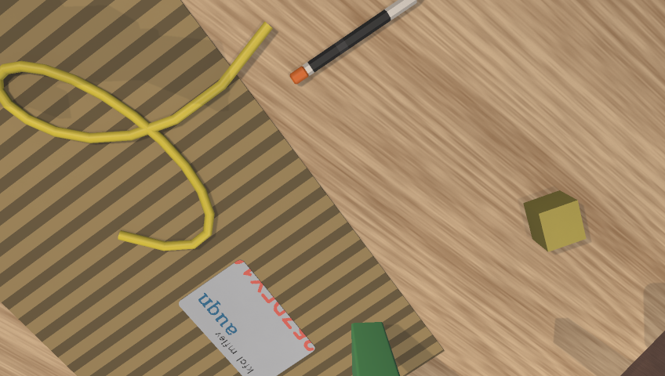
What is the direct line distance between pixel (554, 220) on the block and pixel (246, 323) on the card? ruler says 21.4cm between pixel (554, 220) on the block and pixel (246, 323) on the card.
21.4cm
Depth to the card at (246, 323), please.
Roughly 35.6cm
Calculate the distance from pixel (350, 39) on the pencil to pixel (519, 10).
Roughly 10.5cm
